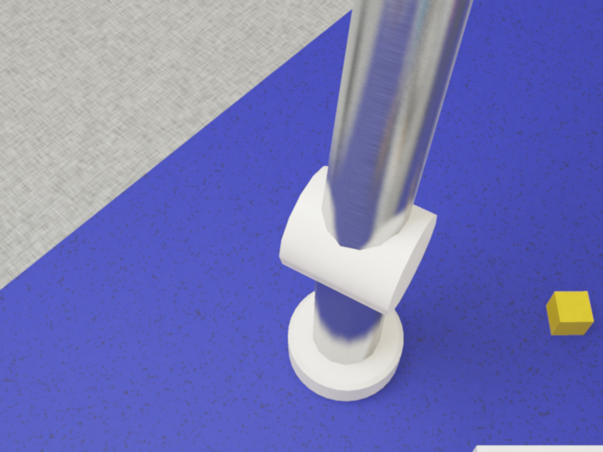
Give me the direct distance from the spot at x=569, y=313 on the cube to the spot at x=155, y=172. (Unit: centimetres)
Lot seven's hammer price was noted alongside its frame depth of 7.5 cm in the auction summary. ~41.6 cm
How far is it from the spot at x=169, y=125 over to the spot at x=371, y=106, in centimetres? ~164.8 cm
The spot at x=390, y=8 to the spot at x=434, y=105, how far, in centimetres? ~7.1 cm
